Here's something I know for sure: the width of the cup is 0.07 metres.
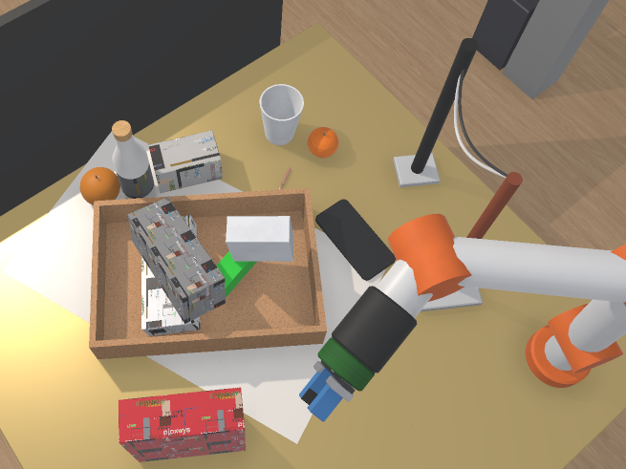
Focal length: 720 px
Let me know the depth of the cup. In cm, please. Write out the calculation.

Physical span ≈ 7.0 cm (your figure)
Edge pixels: (262, 114), (300, 114)
Span in the image = 300 − 262 = 38 px
Depth = focal length × physical span ÷ span in the image = 720 × 7.0 ÷ 38 = 132.6 cm
